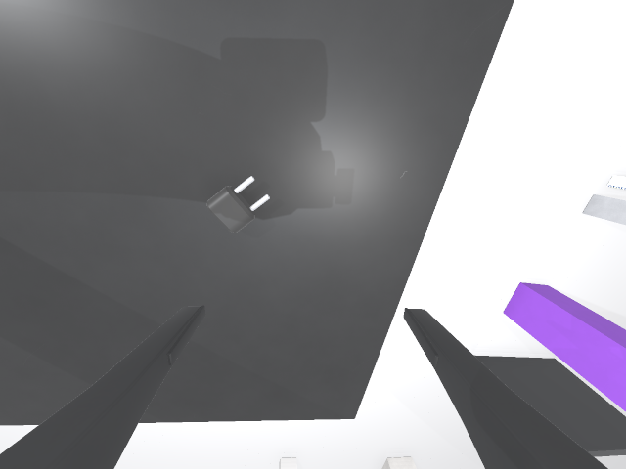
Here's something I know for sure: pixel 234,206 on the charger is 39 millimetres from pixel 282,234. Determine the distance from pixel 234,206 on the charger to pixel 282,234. 39 millimetres
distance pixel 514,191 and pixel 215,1 about 934 millimetres
